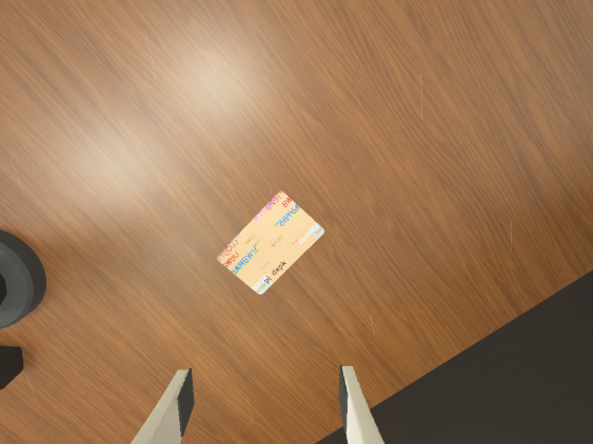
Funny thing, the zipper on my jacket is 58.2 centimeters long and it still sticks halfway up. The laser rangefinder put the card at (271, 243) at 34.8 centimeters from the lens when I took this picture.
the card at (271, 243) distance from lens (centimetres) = 34.8
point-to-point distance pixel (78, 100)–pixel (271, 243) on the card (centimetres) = 20.6
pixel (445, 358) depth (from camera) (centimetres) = 38.5
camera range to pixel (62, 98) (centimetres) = 31.2
